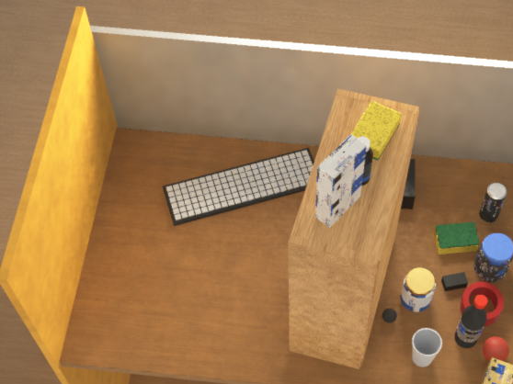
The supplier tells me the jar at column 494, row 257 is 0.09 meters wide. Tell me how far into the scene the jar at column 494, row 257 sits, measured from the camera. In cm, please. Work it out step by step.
True size ≈ 9.0 cm (your figure)
Edges: (478, 251), (510, 263)
Size in the image = √((510 - 478)² + (263 - 251)²) = 34 px
Focal length ≈ 960 px
Distance from the camera = focal length × true size / size in the image = 960 × 9.0 / 34 = 254.1 cm
